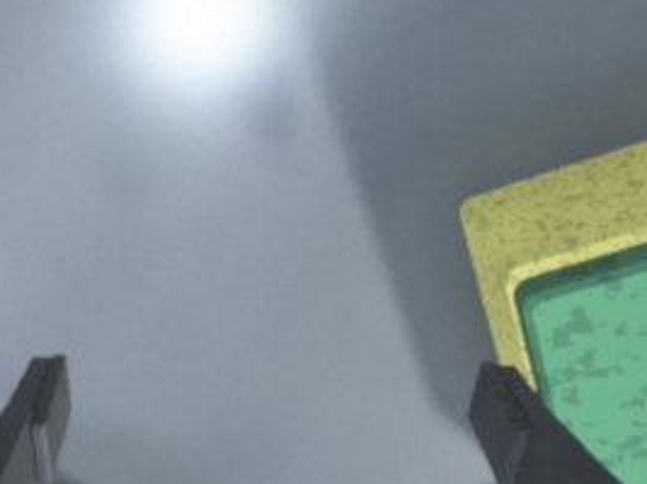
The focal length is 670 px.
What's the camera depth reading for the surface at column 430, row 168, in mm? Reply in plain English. The distance from the camera to the surface at column 430, row 168 is 128 mm.
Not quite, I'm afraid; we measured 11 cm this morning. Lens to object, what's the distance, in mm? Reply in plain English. Relative to the camera, the surface at column 430, row 168 sits at a depth of 110 mm.
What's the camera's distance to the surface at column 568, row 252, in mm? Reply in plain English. The camera sees the surface at column 568, row 252 at a depth of 93 mm.
